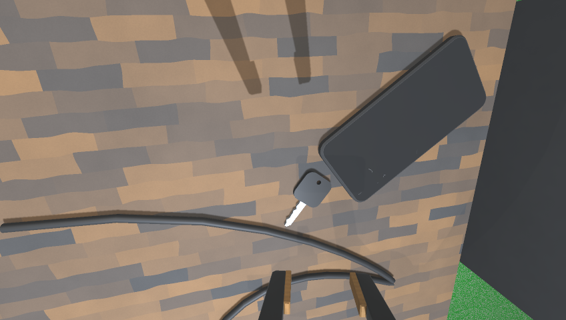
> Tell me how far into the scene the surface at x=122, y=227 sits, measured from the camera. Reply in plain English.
It's about 19.4cm away.
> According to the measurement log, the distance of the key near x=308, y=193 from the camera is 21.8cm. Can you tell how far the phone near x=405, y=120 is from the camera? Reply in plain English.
The camera is 21.1cm from the phone near x=405, y=120.
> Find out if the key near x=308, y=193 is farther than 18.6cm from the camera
yes
